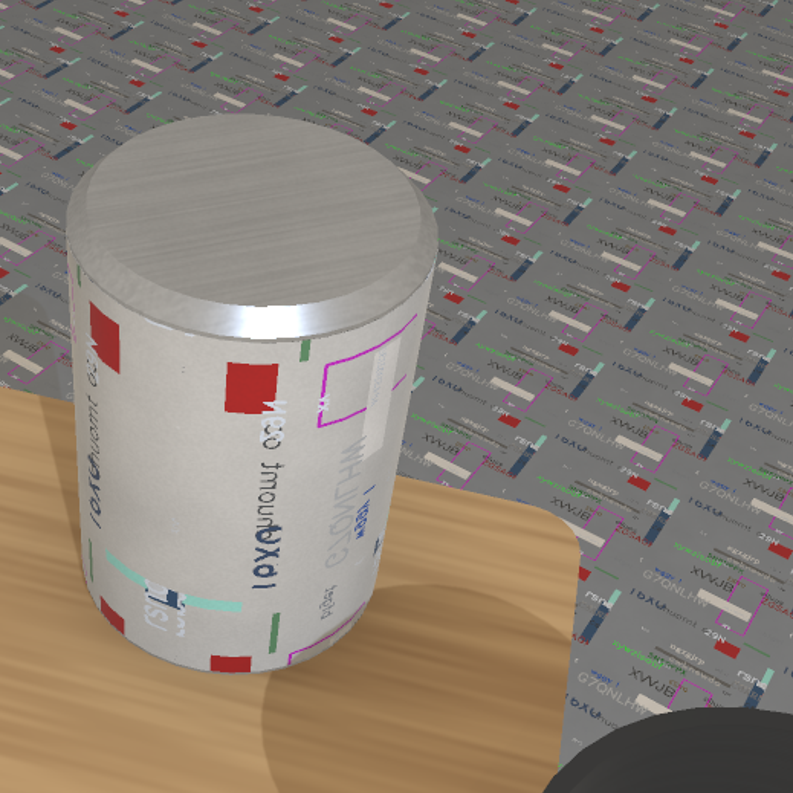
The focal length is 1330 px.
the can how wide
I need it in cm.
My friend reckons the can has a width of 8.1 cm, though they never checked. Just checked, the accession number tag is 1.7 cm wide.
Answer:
6.9
